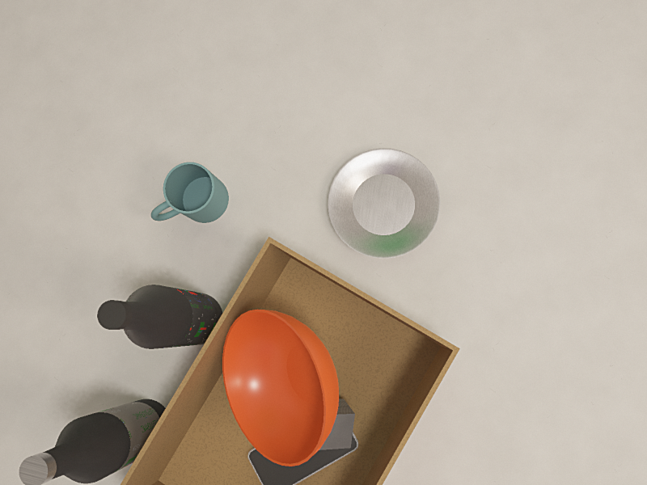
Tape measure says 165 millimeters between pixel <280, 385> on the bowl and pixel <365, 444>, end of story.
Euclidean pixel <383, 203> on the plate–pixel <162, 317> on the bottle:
368 millimeters
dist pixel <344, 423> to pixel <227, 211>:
351 millimeters
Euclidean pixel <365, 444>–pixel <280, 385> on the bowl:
165 millimeters
